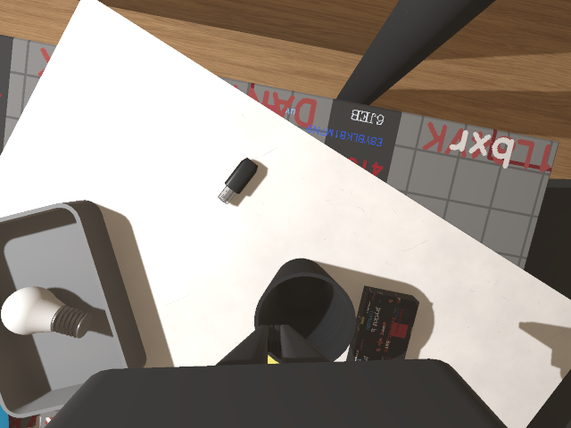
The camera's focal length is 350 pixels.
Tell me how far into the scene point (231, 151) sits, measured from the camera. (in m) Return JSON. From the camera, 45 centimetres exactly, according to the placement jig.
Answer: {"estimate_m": 0.45}
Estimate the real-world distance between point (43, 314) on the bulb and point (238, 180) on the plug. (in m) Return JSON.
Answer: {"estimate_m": 0.283}
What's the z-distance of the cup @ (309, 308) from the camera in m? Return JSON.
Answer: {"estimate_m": 0.466}
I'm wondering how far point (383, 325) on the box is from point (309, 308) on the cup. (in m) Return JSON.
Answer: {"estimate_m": 0.095}
